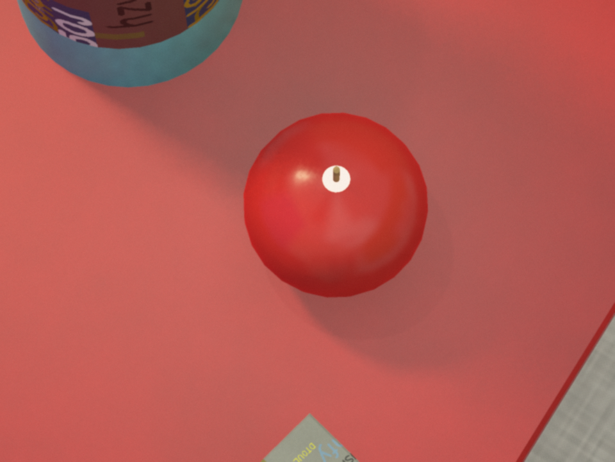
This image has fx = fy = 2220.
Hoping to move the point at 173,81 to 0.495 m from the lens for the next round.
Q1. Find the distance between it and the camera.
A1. 0.843 m

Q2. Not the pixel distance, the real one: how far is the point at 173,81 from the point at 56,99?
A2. 0.045 m

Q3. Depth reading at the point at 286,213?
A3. 0.77 m

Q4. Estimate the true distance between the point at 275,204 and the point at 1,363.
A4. 0.123 m

